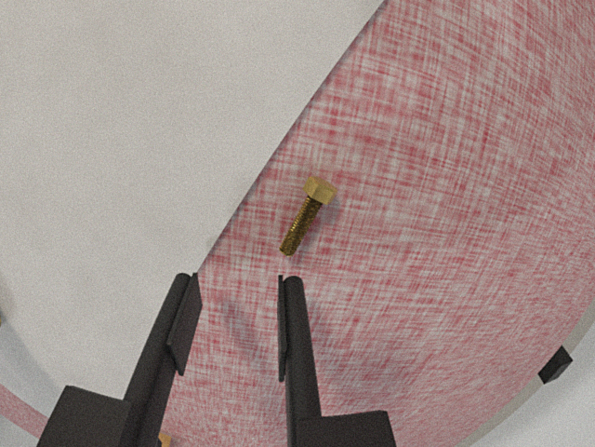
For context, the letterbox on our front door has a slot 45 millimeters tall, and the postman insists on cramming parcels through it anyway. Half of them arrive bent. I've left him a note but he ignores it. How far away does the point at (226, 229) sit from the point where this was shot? About 97 millimeters
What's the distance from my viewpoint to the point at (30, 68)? About 59 millimeters
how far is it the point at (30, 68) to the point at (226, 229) About 107 millimeters
